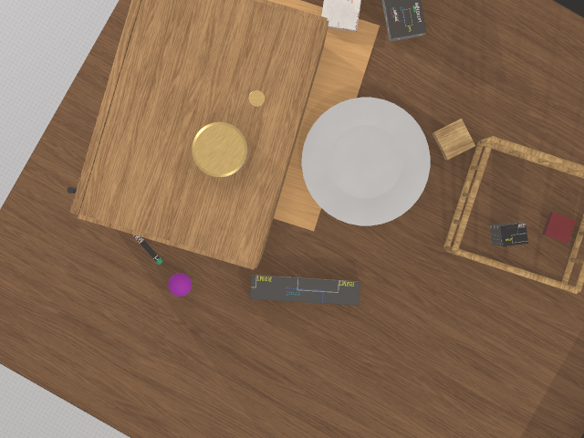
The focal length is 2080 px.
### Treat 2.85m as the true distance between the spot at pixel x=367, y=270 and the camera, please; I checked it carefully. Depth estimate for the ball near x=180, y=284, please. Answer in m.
2.82

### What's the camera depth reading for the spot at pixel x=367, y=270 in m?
2.85

